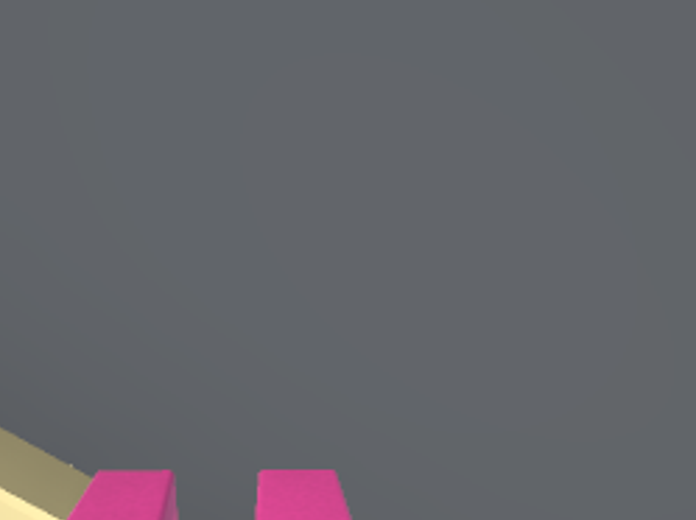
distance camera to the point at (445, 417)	18 centimetres
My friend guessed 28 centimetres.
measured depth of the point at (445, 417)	18 centimetres
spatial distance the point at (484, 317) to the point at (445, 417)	2 centimetres
